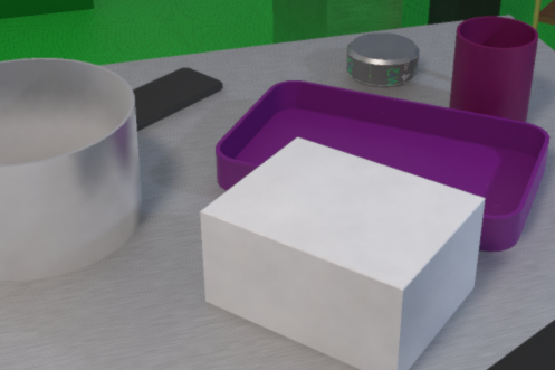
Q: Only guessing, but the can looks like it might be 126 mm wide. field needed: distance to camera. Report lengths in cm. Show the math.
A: Real span ≈ 8.3 cm
Edge pixels: (346, 59), (418, 59)
Span in pixels = 418 - 346 = 72 px
Focal length ≈ 980 px
Depth = focal length * real span / span in pixels = 980 * 8.3 / 72 = 113.0 cm
